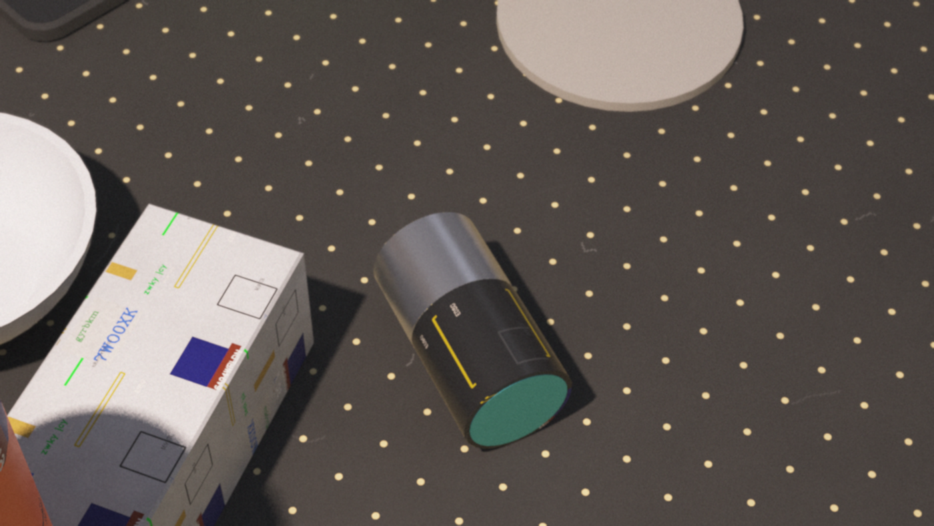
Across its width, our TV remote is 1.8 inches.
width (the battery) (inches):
1.3
